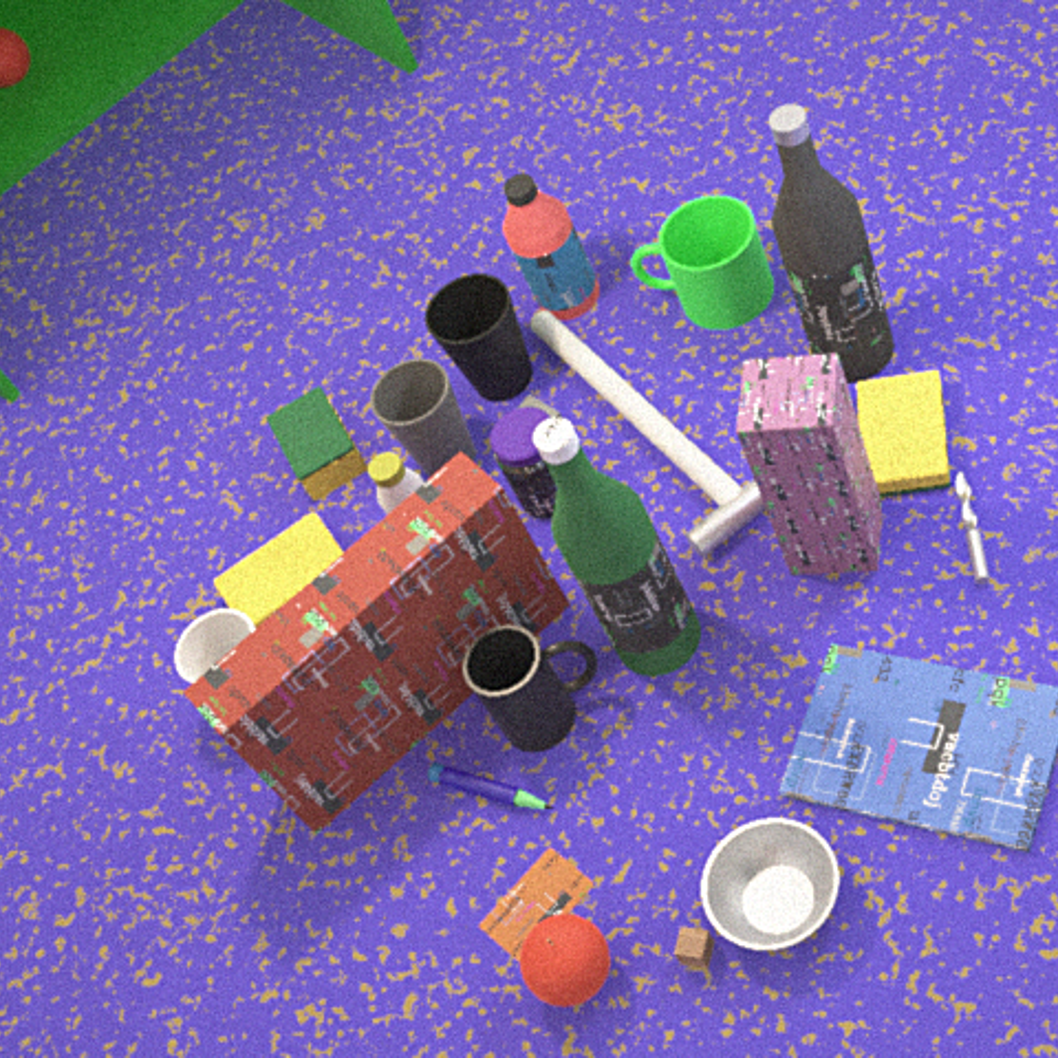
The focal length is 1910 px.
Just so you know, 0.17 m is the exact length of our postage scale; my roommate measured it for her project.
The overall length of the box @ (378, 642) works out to 0.3 m.
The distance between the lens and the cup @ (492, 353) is 1.8 m.
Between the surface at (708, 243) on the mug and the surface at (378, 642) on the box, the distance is 0.6 m.
